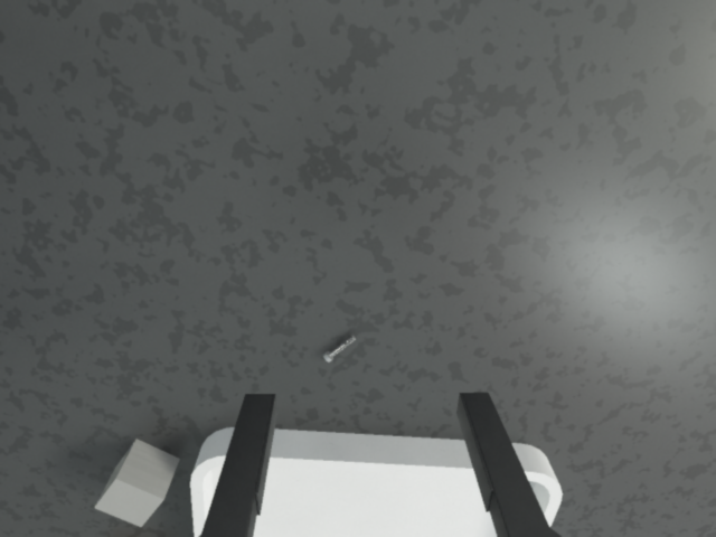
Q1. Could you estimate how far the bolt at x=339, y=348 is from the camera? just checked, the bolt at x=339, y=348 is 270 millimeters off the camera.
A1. 270 millimeters.

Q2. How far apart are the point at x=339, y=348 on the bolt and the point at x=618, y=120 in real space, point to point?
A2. 179 millimeters.

